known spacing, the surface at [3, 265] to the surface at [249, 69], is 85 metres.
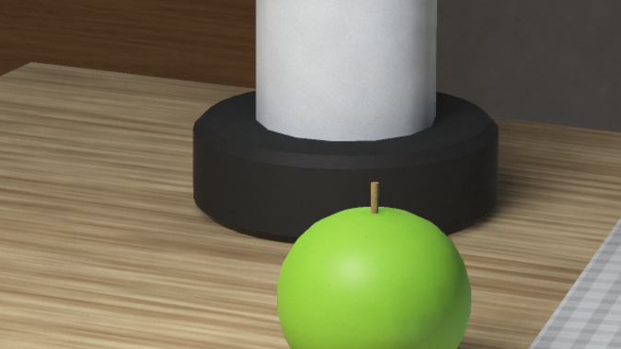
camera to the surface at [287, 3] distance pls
1.38 metres.
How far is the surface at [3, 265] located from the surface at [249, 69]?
Roughly 1.08 metres. The 85 metres figure must have the wrong number or unit.
